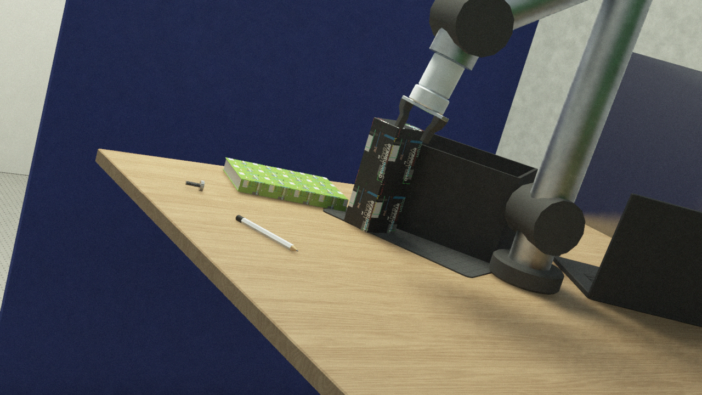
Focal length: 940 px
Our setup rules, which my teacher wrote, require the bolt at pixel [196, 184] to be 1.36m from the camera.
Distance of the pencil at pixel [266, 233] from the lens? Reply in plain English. 1.52m.
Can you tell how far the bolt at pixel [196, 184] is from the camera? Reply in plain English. 1.68m from the camera.
